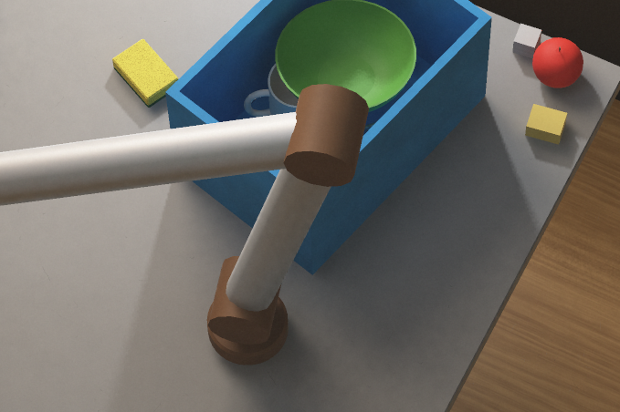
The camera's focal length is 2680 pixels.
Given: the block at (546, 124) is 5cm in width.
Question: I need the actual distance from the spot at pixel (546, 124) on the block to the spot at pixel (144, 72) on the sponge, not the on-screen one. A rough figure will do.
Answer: 57cm

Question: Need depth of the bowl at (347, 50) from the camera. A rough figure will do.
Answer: 374cm

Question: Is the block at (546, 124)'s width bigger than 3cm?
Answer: Yes

